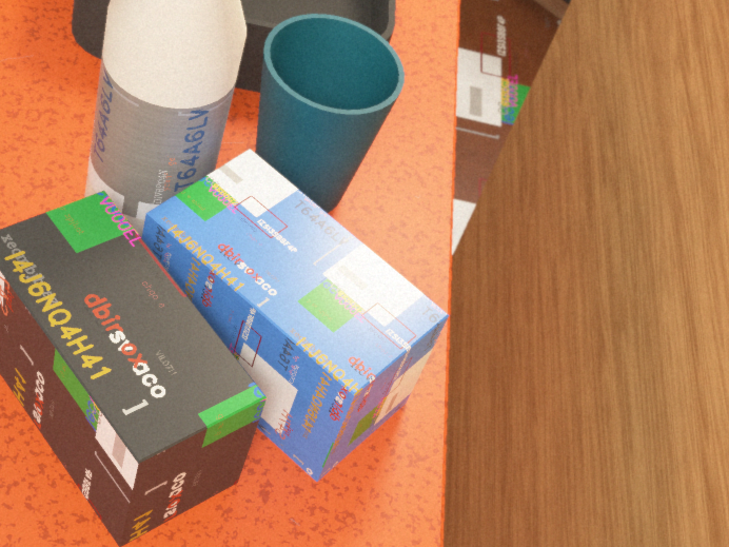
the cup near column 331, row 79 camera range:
27.4 inches.
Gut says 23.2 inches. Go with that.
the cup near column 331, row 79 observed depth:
27.4 inches.
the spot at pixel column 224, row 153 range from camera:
28.2 inches.
